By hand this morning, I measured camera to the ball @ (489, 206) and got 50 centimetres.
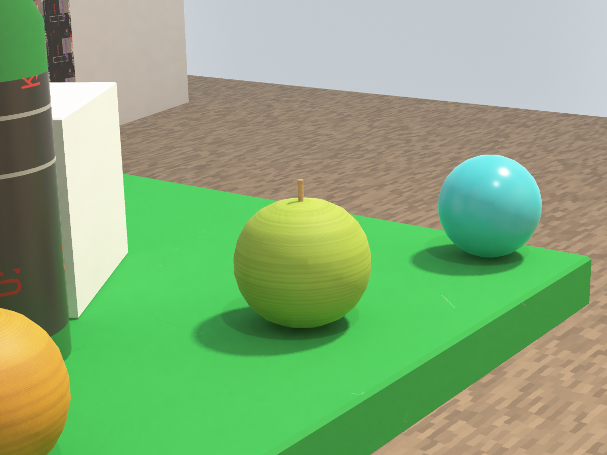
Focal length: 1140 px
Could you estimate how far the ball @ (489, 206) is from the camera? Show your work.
Distance from the camera ~ 50.0 cm (from the question)
No estimate is needed, so the answer is 50.0 cm.
